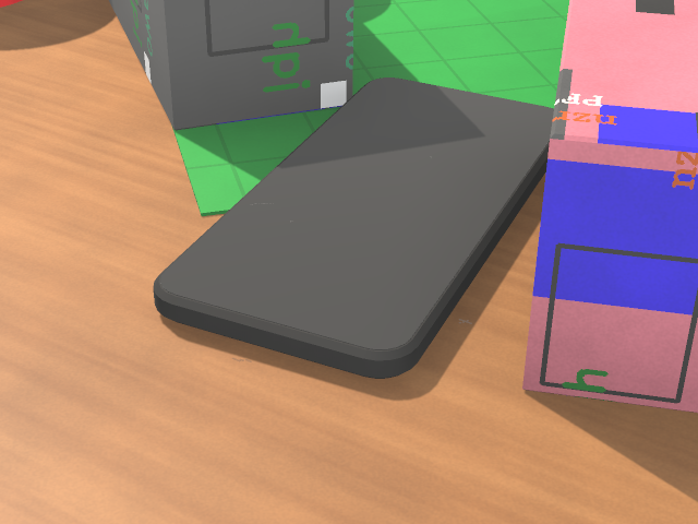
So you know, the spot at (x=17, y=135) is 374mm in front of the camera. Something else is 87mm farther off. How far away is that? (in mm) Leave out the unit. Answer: 461
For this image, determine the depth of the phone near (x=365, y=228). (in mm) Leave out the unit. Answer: 311
